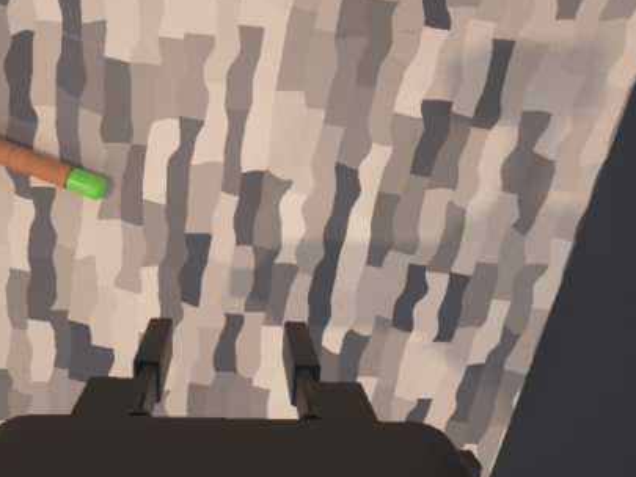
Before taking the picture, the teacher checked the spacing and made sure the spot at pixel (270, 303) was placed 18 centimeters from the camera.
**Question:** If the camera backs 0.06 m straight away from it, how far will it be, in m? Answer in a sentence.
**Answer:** That would be 0.24 m.

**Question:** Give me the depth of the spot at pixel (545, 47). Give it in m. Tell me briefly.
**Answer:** Depth: 0.165 m.

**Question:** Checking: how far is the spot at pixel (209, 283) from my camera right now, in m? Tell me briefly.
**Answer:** 0.175 m from the camera.

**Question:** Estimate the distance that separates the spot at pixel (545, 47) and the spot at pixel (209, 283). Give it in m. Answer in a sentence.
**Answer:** It comes to 0.134 m.

